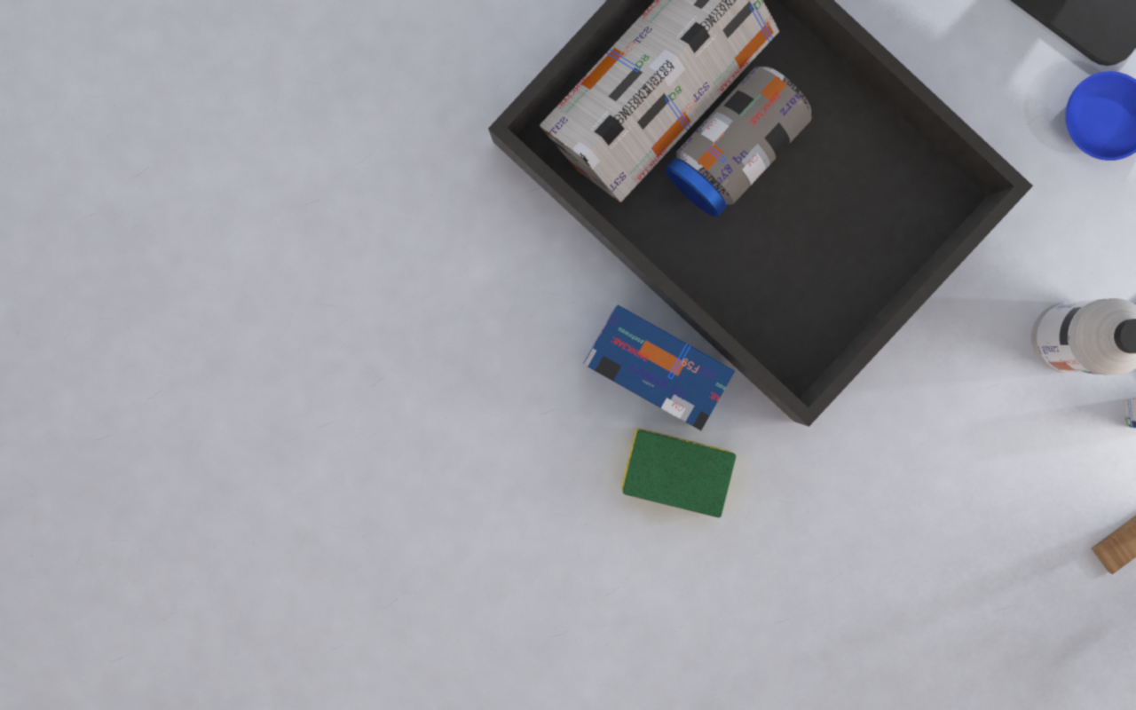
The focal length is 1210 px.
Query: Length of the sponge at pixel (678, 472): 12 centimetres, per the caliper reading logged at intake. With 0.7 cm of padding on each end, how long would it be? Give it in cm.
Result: 13.4 cm.
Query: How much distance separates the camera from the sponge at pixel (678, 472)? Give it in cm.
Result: 140.3 cm.
